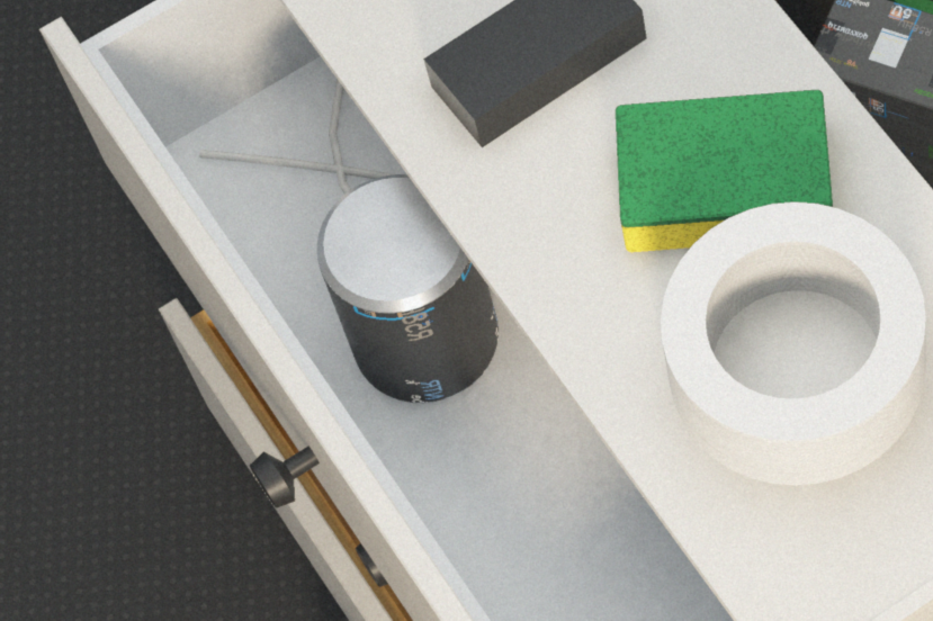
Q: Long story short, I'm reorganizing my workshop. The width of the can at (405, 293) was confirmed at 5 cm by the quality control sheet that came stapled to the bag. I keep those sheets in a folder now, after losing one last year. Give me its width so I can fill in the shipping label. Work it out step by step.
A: Real span = 5.0 cm (from the question)
There's nothing to calculate: the width is 5.0 cm.
